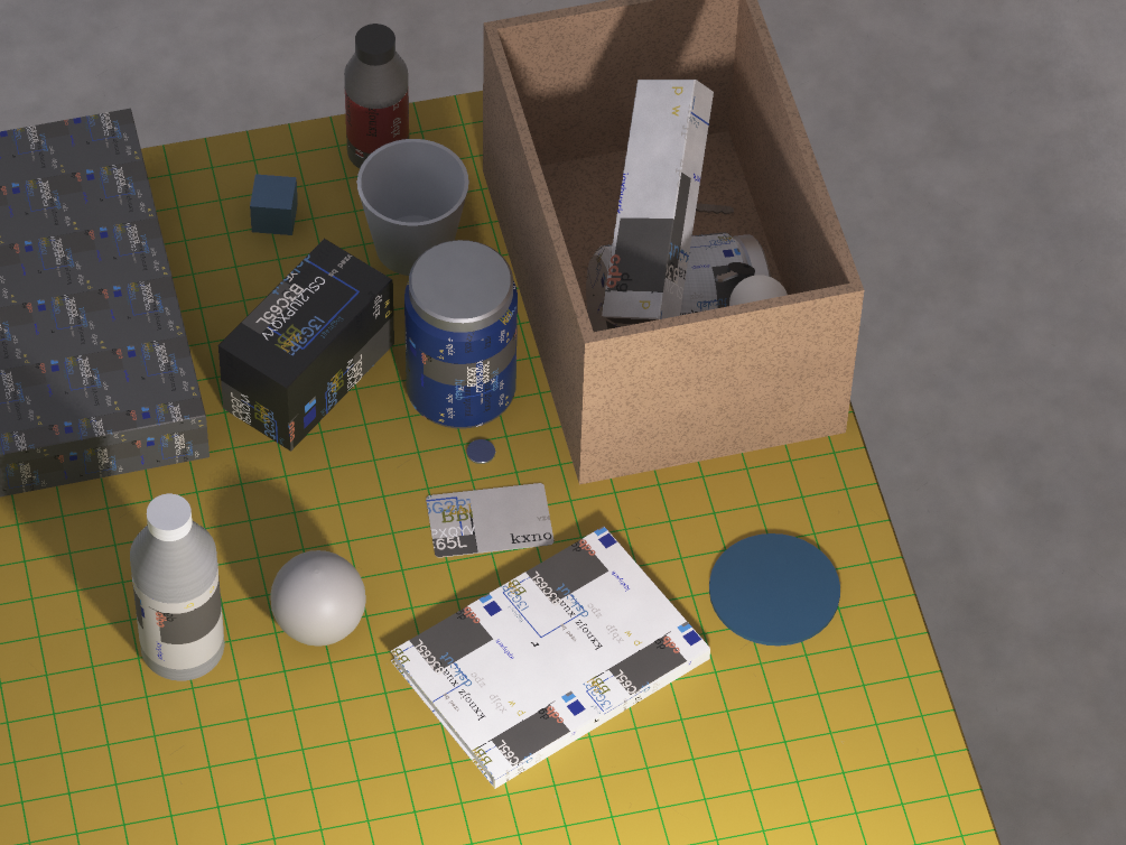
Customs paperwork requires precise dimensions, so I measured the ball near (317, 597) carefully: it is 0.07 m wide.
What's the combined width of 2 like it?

0.14 m

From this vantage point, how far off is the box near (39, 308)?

3.27 m

